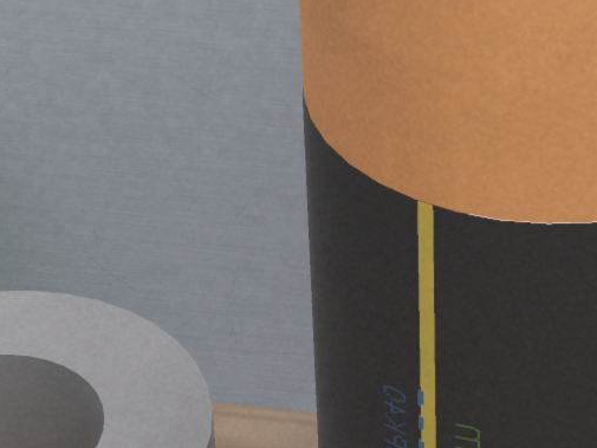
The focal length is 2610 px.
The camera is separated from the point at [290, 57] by 202.3 cm.
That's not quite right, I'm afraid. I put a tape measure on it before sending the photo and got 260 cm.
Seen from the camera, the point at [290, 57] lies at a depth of 260 cm.
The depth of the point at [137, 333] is 49.2 cm.
